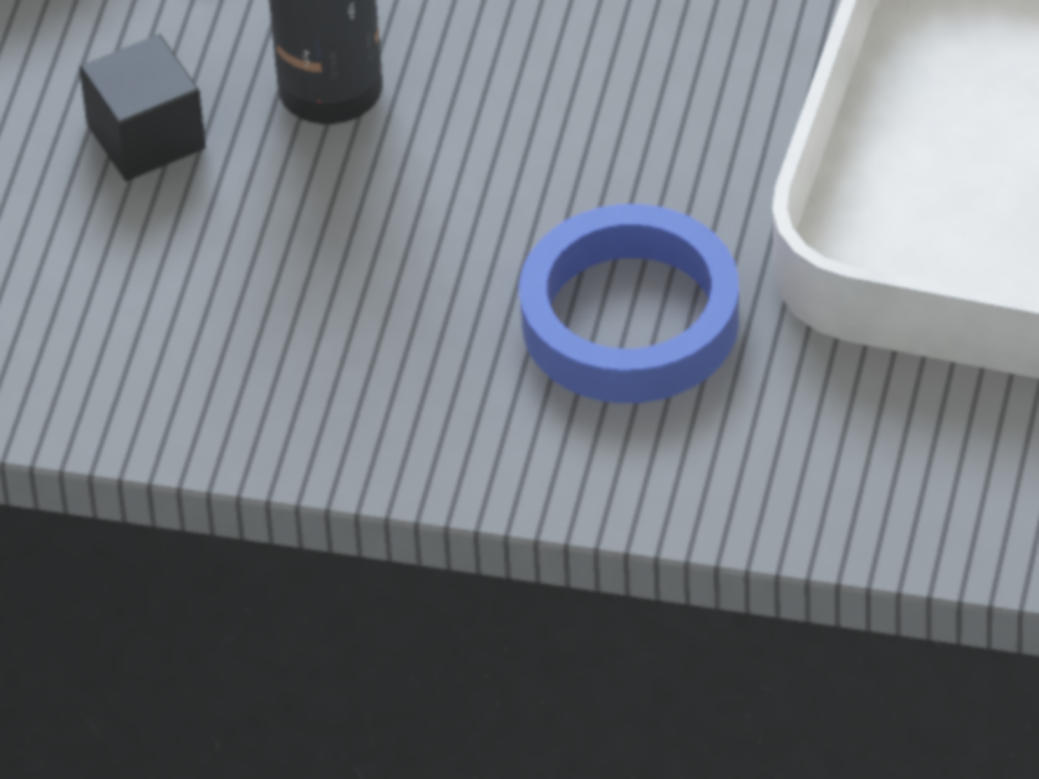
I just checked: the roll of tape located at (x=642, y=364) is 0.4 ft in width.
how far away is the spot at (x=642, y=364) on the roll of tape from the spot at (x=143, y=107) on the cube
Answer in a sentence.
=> It comes to 1.1 ft.
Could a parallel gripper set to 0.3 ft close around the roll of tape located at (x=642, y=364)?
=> No
